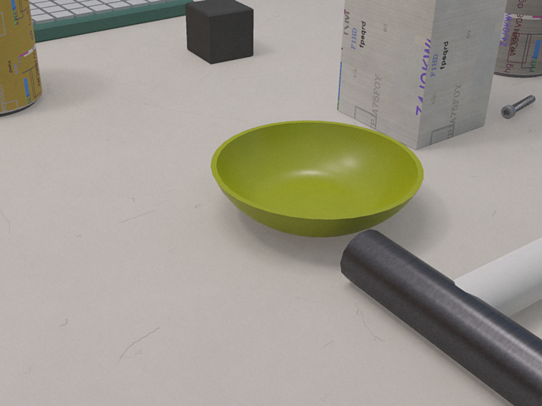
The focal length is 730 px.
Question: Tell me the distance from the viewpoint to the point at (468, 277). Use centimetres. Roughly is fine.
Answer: 31 centimeters

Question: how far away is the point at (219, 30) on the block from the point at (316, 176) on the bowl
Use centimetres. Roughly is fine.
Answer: 22 centimeters

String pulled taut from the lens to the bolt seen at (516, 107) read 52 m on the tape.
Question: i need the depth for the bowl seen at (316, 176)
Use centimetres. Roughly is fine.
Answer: 43 centimeters

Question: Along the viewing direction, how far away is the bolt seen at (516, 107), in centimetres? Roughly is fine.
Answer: Roughly 52 centimeters. The 52 m figure must have the wrong number or unit.

